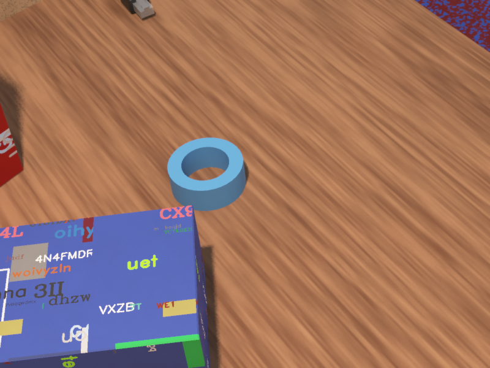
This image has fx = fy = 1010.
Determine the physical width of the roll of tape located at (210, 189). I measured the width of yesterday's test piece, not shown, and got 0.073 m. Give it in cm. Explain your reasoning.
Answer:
Depth ≈ 65.7 cm
Opposite edges: (170, 181), (243, 166)
Size in pixels = √((243 - 170)² + (181 - 166)²) = 75 px
True size = depth × size in pixels / focal length = 65.7 × 75 / 1010 = 4.9 cm
